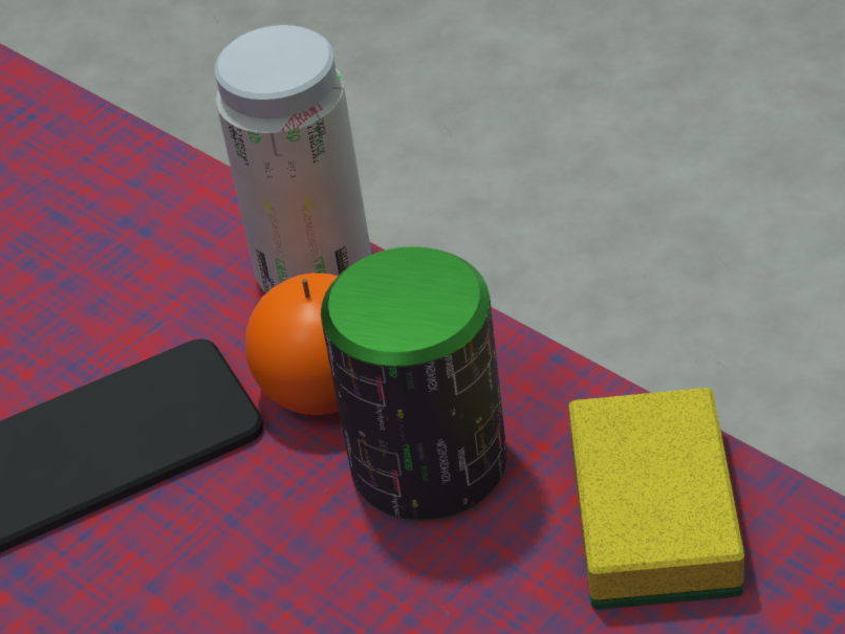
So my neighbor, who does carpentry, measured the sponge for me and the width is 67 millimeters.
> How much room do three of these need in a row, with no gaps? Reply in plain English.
It works out to 201 millimeters.
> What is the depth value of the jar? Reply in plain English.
That's 943 millimeters.
